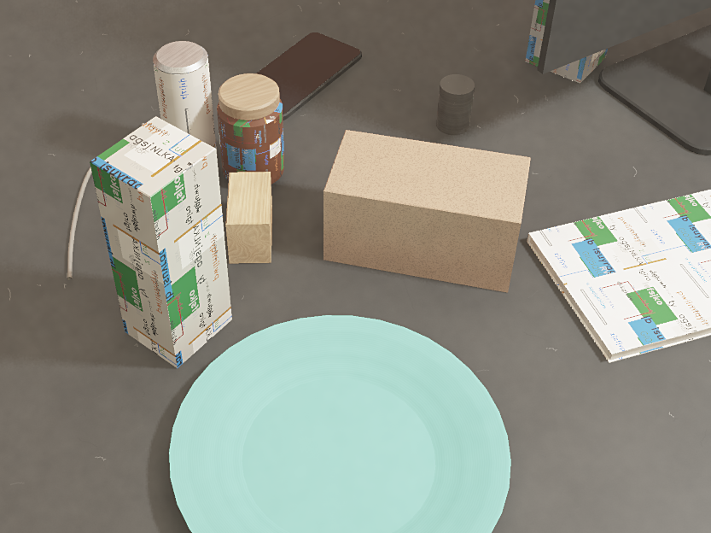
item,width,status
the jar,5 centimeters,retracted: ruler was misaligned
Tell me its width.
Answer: ~6.2 centimeters
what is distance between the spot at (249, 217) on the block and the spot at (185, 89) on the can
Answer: ~14.6 centimeters
